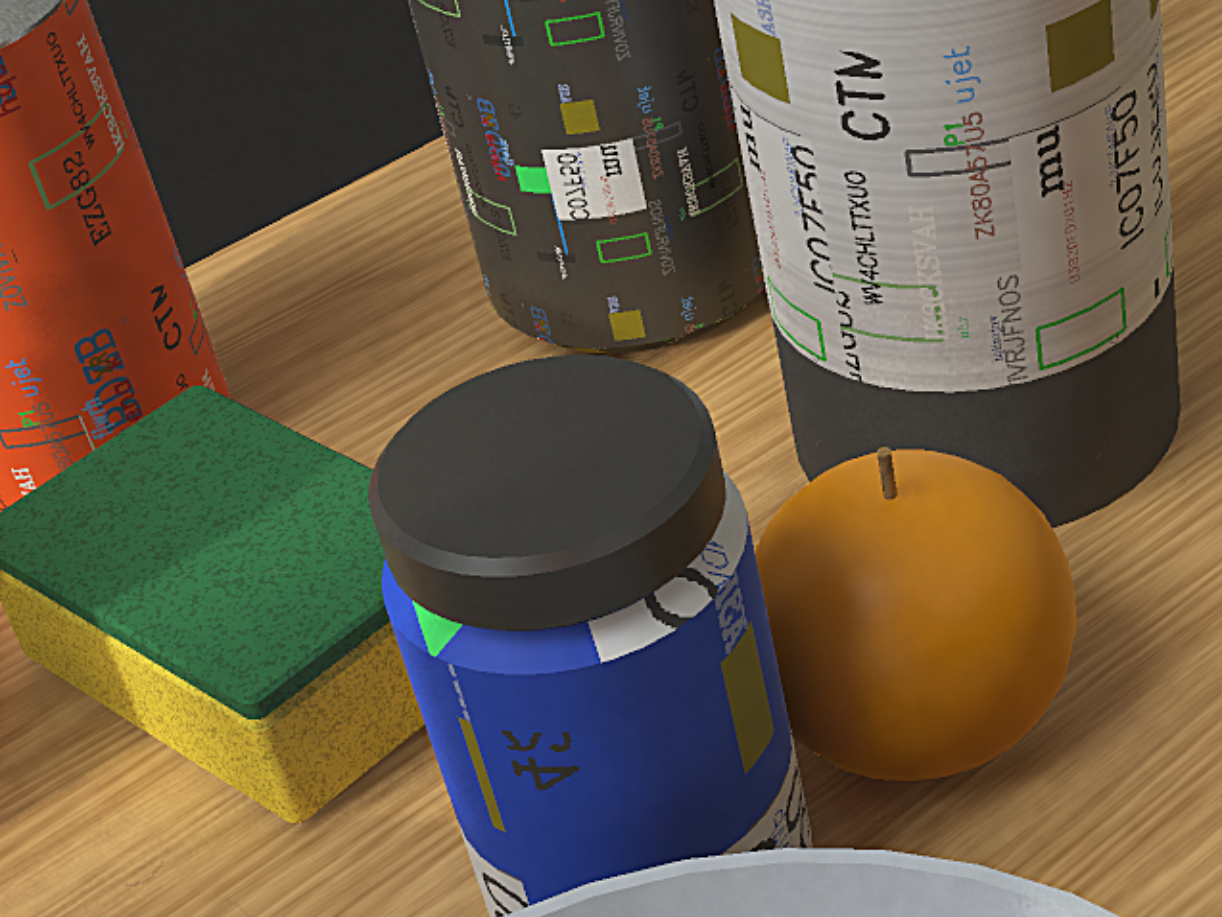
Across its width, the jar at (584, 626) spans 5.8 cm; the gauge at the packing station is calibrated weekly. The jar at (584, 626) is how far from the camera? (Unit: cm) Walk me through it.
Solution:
True size = 5.8 cm (from the question)
Edges: (406, 663), (759, 582)
Apparent size = √((759 - 406)² + (663 - 582)²) = 362 px
Focal length ≈ 2410 px
Depth = focal length × true size / apparent size = 2410 × 5.8 / 362 = 38.6 cm
